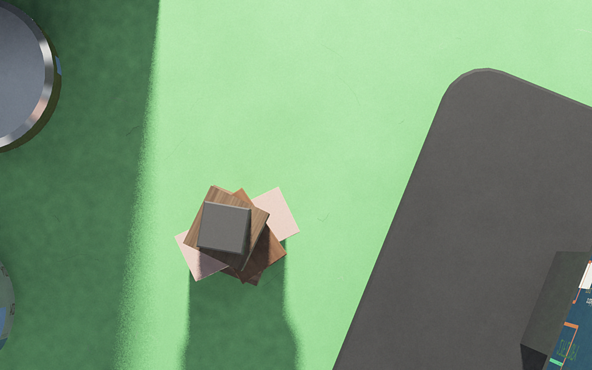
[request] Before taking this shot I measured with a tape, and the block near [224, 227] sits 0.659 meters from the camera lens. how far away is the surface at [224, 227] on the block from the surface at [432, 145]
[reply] approximately 0.18 meters
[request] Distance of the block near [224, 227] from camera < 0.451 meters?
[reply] nope
